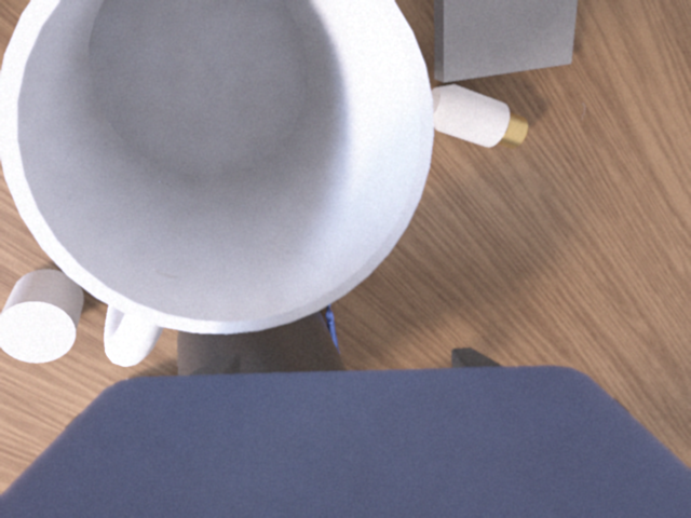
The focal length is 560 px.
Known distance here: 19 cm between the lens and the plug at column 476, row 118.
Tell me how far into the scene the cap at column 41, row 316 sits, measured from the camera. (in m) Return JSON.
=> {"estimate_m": 0.171}
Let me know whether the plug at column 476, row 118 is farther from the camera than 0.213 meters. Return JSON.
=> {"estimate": false}
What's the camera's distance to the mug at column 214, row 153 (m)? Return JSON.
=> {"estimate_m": 0.183}
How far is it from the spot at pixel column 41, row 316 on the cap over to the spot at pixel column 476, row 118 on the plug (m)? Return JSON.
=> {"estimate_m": 0.152}
